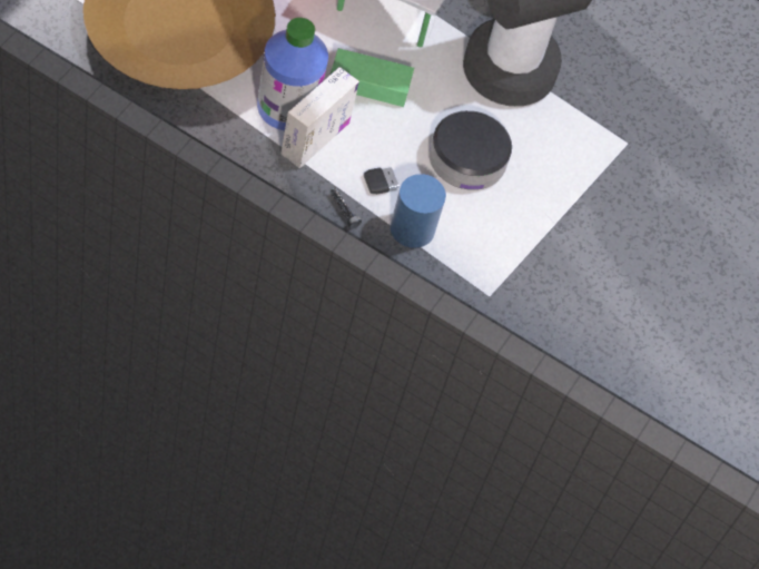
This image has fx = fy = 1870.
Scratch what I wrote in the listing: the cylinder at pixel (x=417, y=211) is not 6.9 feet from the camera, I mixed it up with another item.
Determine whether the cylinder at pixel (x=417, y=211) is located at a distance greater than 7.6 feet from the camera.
No.

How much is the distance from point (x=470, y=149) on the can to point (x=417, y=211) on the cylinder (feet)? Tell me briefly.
Point (x=470, y=149) on the can and point (x=417, y=211) on the cylinder are 0.4 feet apart.

